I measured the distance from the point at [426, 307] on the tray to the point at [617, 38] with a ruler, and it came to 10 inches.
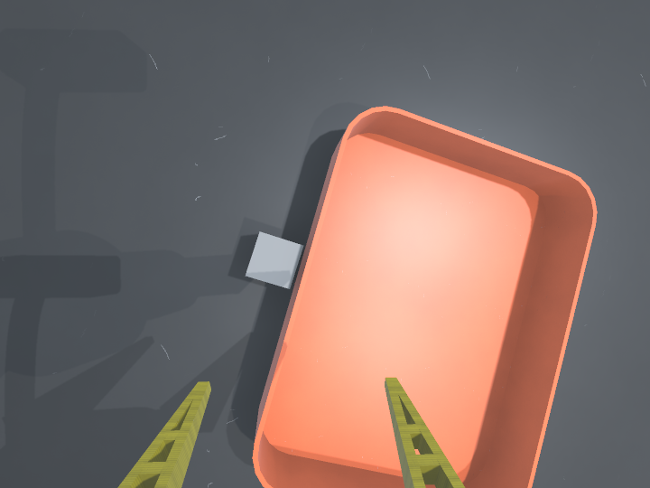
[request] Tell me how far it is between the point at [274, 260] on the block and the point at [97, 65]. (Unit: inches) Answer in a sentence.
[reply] The 3D distance between the point at [274, 260] on the block and the point at [97, 65] comes to 6.3 inches.
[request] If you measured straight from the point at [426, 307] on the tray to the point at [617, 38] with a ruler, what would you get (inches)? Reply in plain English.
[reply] Straight-line distance, the point at [426, 307] on the tray to the point at [617, 38]: 10 inches.
